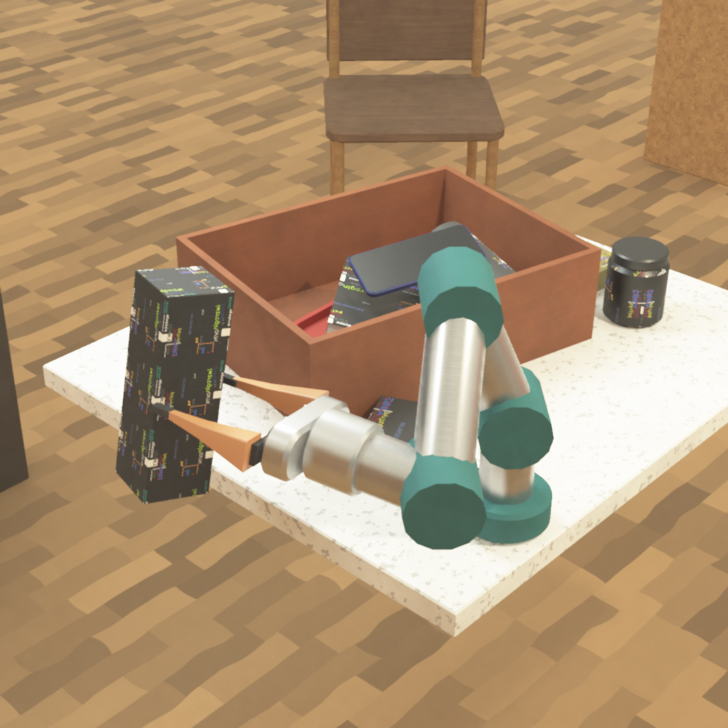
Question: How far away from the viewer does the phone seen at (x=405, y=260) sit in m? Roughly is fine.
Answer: 1.6 m

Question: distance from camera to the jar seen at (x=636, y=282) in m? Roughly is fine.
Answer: 1.6 m

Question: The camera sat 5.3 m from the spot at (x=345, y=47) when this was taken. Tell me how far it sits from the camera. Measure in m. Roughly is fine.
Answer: 5.3 m

